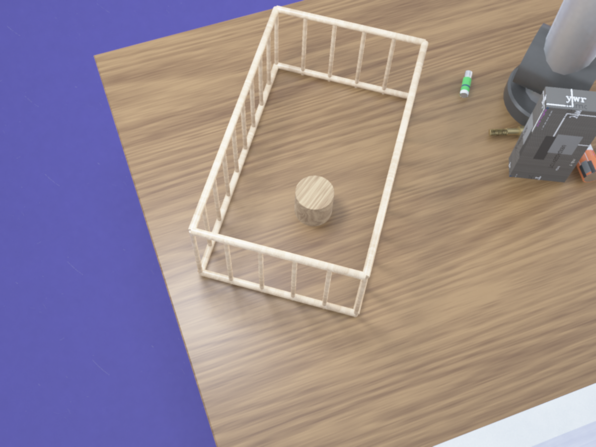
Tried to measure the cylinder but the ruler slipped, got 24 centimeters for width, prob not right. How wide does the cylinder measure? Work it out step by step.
Distance: about 113.4 cm
Endpoints: (295, 200), (333, 201)
Span in pixels = sqrt((333 - 295)^2 + (201 - 200)^2) = 38 px
Focal length: about 750 px
Physical span = distance * span in pixels / focal length = 113.4 * 38 / 750 = 5.7 cm
